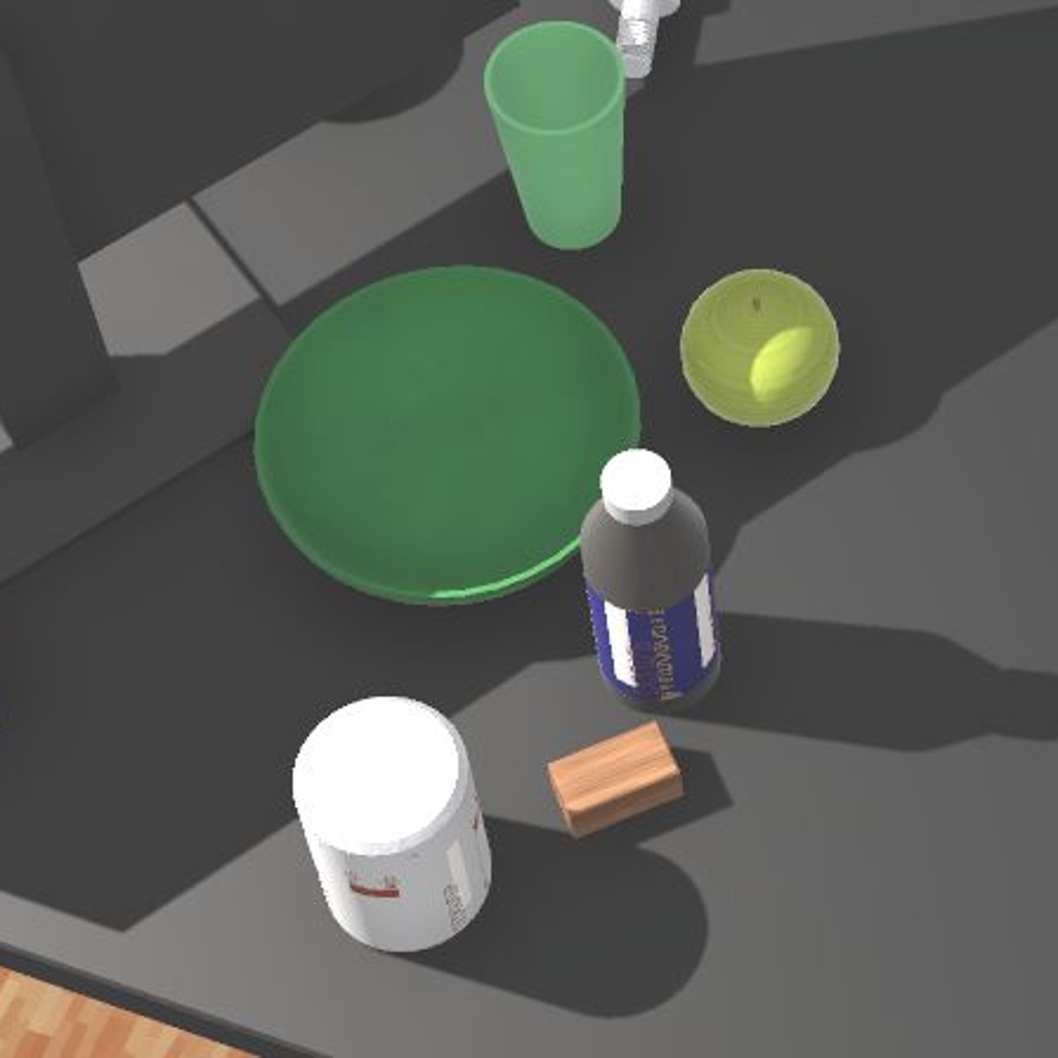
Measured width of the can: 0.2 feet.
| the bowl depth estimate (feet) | 5.3 |
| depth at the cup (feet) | 5.4 |
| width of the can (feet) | 0.2 |
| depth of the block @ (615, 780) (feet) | 4.9 |
